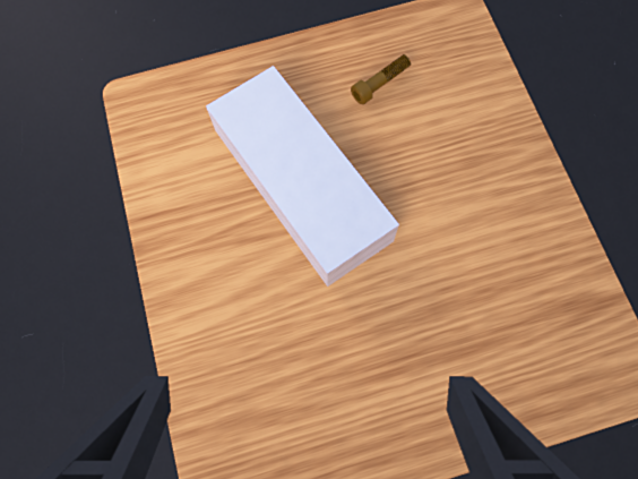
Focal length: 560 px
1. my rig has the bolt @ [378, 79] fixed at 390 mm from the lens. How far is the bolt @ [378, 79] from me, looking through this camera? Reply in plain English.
Based on your figure, 390 mm.
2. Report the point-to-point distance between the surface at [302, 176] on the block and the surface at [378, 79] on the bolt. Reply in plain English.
It comes to 98 mm.
